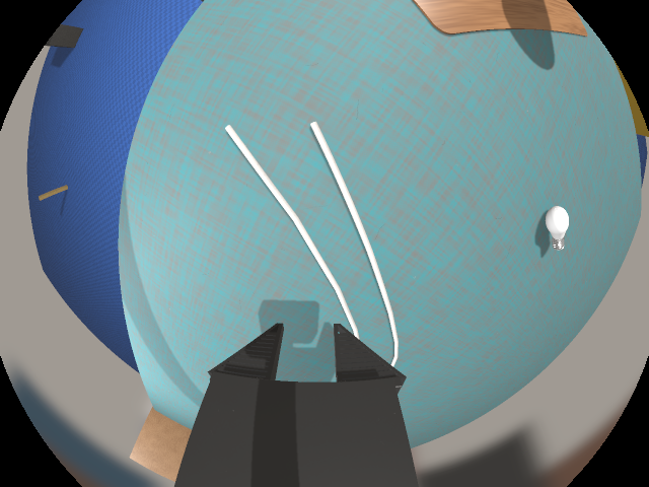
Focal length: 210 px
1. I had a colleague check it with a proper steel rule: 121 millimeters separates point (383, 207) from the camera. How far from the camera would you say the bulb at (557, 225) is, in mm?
The camera is 97 millimeters from the bulb at (557, 225).
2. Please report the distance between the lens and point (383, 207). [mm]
The depth is 121 millimeters.
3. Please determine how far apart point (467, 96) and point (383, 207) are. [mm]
I get 93 millimeters.
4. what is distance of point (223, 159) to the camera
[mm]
The depth is 111 millimeters.
